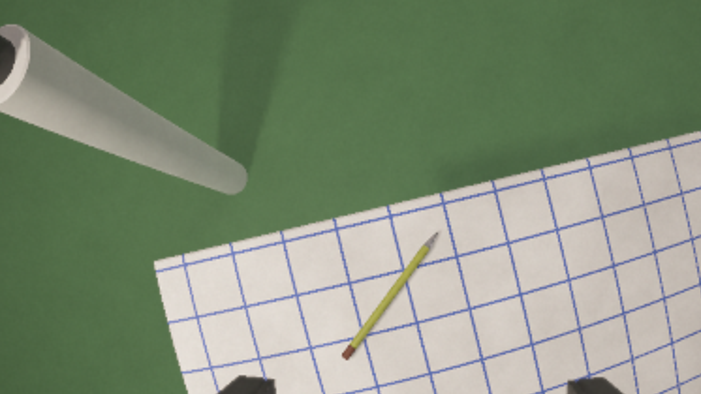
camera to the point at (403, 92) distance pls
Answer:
About 1360 millimetres from the camera.
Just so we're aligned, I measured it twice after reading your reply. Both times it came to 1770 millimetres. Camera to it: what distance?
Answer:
Depth: 1770 millimetres.
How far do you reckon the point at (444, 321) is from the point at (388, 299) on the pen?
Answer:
I get 68 millimetres.
